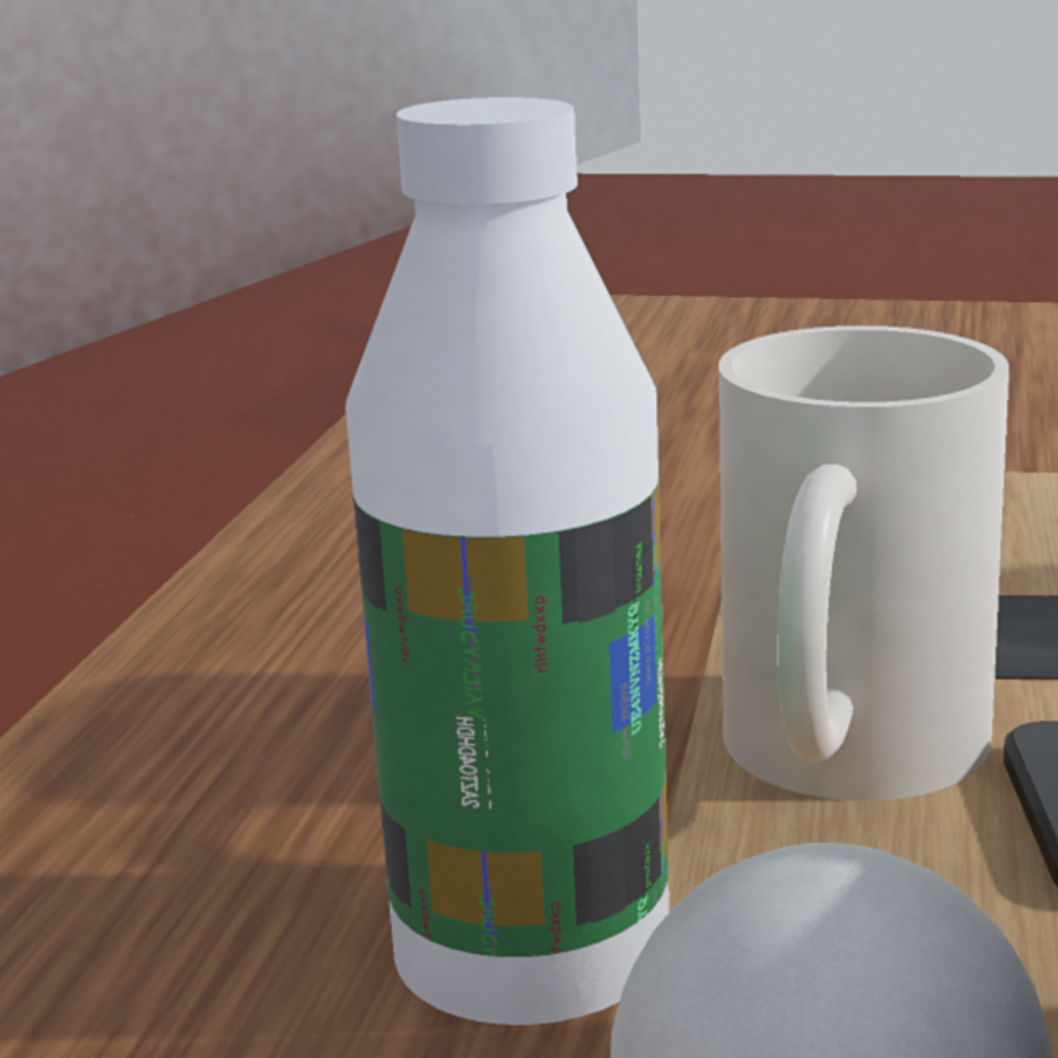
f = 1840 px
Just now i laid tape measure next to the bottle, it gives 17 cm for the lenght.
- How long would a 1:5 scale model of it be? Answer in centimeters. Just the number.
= 3.4
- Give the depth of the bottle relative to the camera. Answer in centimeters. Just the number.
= 31.5
